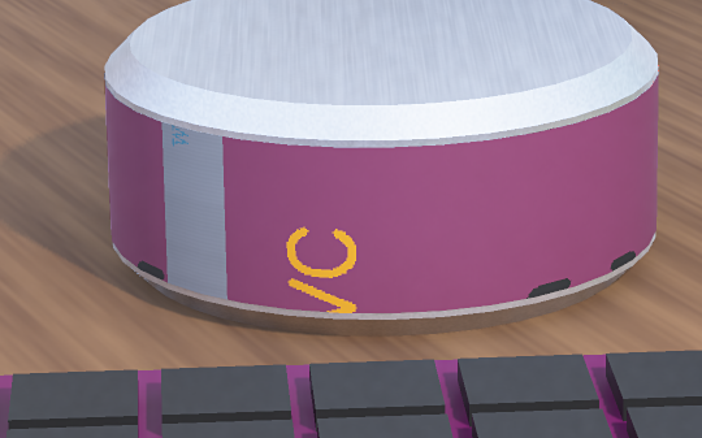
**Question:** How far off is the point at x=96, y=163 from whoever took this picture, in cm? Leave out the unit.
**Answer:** 56

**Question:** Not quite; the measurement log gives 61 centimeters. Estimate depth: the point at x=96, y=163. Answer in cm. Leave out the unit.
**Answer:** 61

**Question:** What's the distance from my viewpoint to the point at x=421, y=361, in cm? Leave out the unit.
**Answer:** 46

